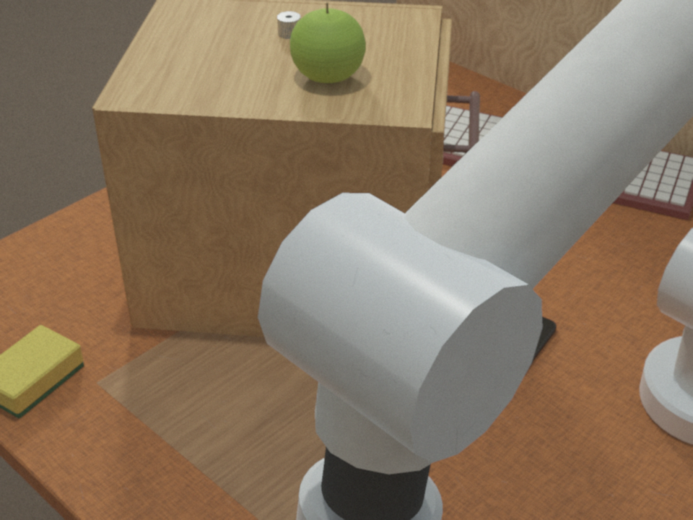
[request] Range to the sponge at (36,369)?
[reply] Roughly 1027mm.
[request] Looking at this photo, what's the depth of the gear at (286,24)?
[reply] Maybe 1054mm.
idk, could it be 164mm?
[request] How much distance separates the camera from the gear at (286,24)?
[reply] Estimated at 1054mm.
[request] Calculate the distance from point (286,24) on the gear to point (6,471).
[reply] Straight line: 1152mm.
